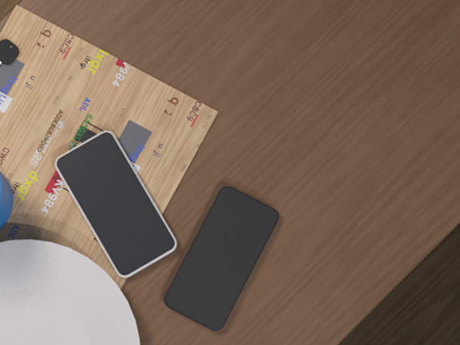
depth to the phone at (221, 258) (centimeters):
155
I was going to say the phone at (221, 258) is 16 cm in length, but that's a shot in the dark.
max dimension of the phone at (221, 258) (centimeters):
15
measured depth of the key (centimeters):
158
